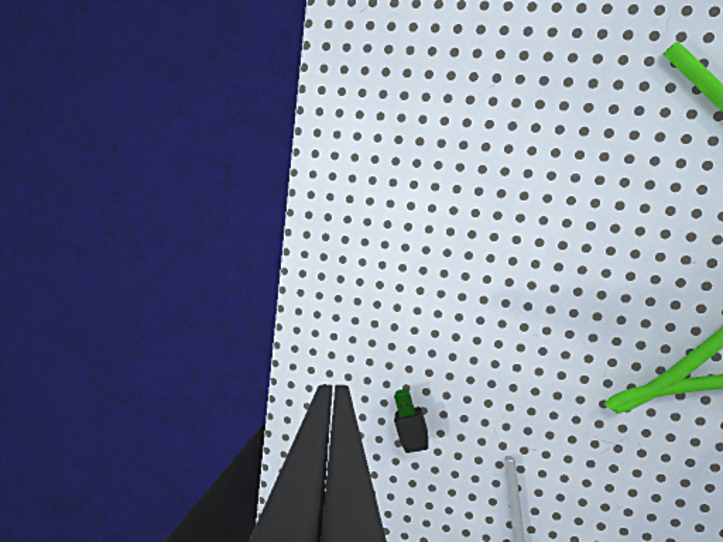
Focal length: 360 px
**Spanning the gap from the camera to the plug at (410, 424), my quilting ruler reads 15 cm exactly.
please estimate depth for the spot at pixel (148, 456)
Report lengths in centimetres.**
about 104.9 centimetres

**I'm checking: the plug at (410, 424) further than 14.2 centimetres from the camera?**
yep

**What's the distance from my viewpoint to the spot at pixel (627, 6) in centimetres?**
about 13.1 centimetres

